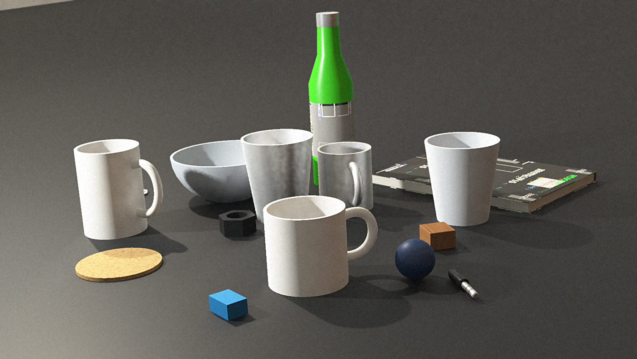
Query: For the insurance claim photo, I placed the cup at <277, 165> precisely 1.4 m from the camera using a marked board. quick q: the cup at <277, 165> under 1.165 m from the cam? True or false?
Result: false
